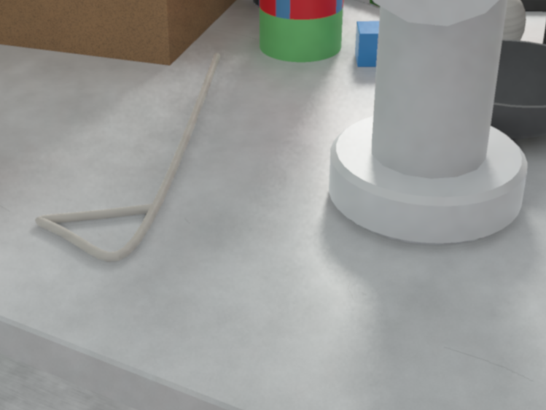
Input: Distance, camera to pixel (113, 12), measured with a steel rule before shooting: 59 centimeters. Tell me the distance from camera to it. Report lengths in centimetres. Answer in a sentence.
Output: In camera coordinates, pixel (113, 12) has a depth of 59 centimeters.
